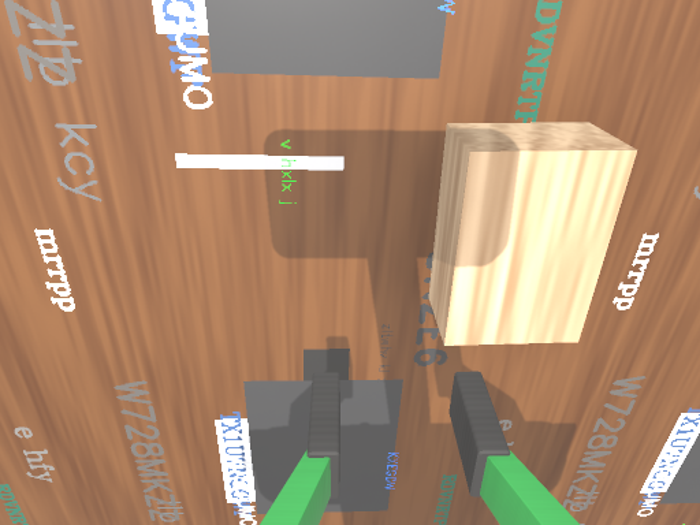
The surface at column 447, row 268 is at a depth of 15.4 cm.
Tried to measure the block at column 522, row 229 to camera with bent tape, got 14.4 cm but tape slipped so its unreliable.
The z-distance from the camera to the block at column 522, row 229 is 14 cm.
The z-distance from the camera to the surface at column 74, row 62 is 13.7 cm.
